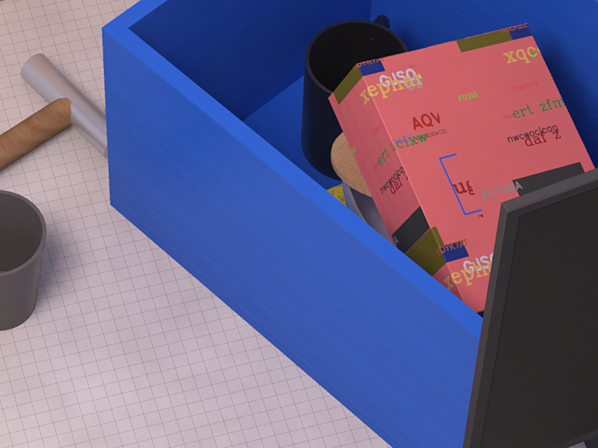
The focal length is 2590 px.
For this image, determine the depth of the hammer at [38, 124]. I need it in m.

2.1

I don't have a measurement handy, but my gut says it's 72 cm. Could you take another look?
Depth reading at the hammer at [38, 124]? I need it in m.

2.1

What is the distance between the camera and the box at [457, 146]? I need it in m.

1.88

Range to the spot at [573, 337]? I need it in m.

1.67

